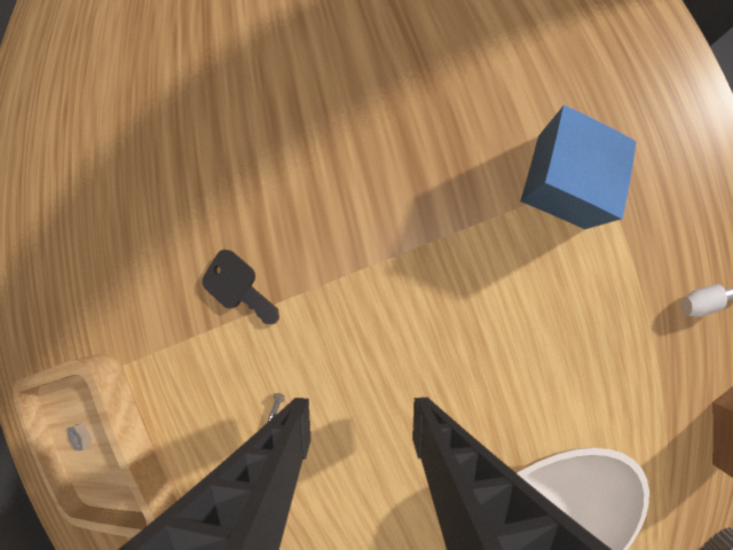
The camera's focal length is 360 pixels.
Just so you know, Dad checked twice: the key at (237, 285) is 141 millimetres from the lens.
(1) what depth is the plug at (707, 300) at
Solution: The camera is 105 millimetres from the plug at (707, 300).
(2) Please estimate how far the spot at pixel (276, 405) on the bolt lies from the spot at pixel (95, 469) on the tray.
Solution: 151 millimetres
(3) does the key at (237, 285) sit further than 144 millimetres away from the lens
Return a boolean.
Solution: false
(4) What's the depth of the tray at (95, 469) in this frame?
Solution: 158 millimetres.
